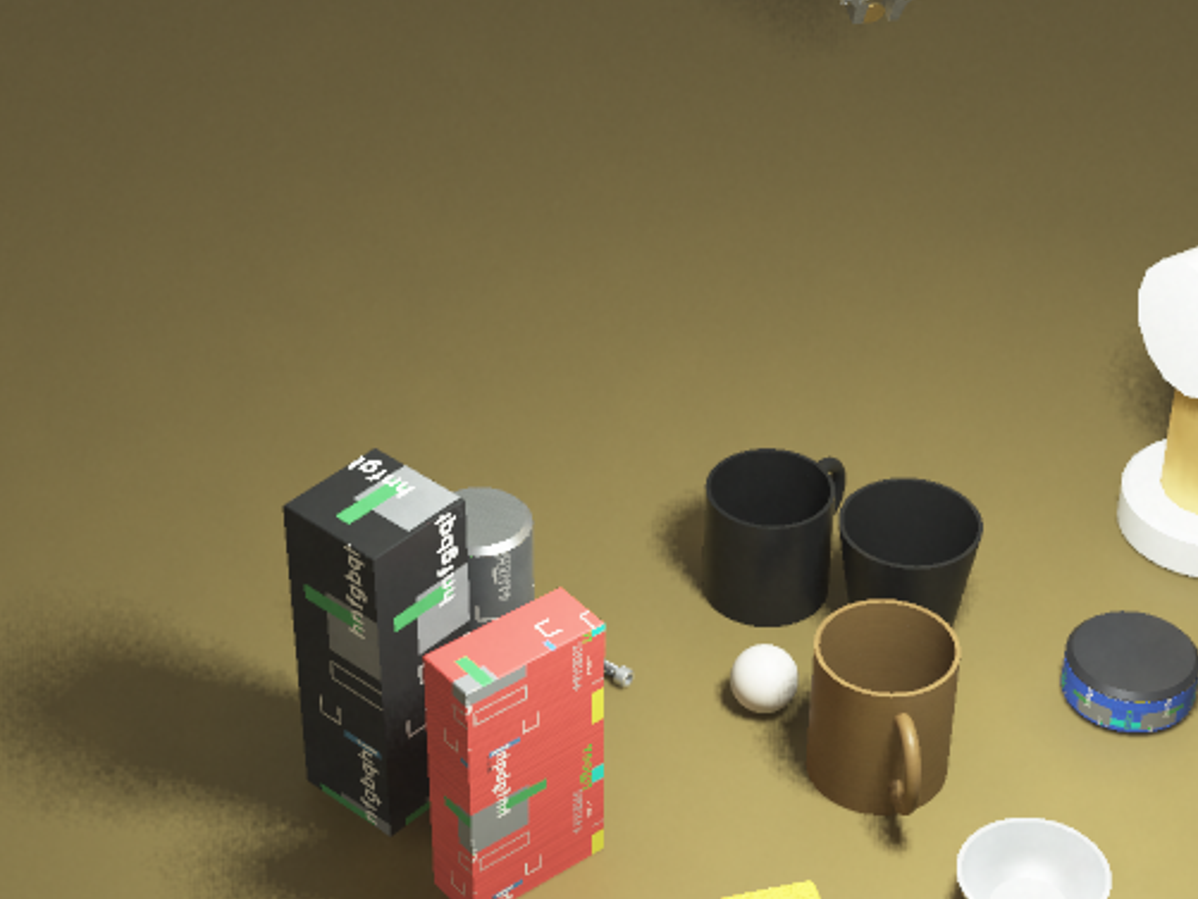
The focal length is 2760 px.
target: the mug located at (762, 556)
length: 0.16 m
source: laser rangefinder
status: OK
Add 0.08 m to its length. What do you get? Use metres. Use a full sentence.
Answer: That comes to 0.24 m.
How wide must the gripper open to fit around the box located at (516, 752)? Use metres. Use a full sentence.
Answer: In reality, the box located at (516, 752) is 0.14 m wide.
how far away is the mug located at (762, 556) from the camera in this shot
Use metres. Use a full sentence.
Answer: Along the camera's viewing axis, the mug located at (762, 556) is 2.38 m out.
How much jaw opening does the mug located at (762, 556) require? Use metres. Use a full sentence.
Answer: Measured across, the mug located at (762, 556) comes to 0.11 m.
